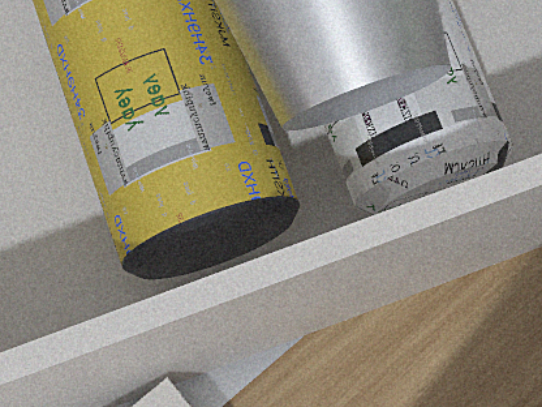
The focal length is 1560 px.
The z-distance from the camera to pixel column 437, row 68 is 0.49 m.
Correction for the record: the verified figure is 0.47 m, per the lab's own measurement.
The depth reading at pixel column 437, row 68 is 0.47 m.
